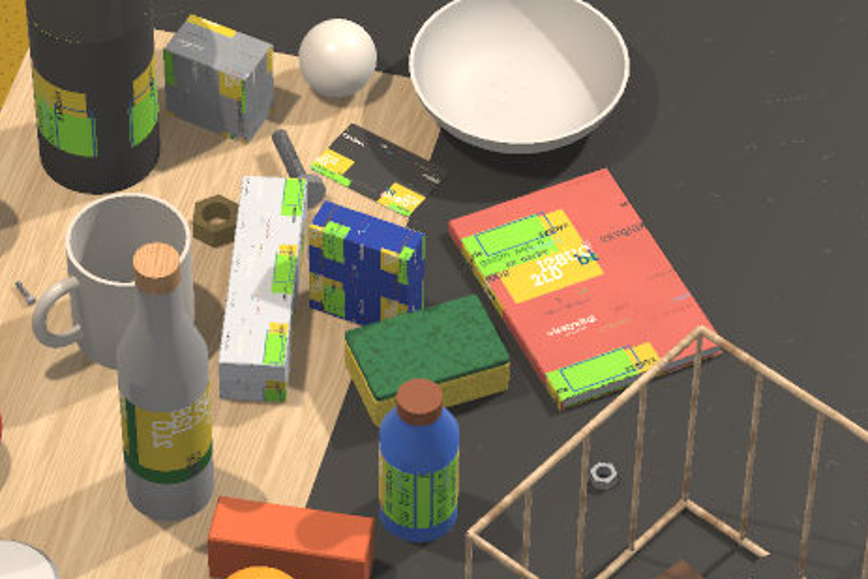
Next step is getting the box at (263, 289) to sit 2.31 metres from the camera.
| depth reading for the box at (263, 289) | 2.91 metres |
